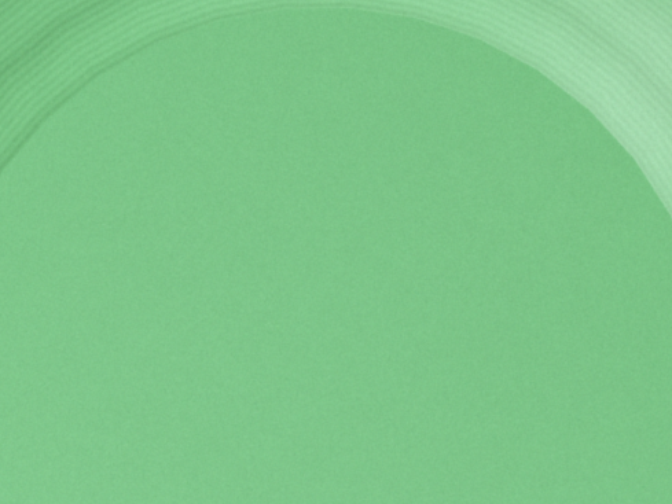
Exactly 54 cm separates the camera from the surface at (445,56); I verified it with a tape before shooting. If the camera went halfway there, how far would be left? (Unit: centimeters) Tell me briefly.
Going by the figure you gave, it's 27 cm.
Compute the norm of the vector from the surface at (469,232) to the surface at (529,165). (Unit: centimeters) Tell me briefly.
I get 1.7 cm.
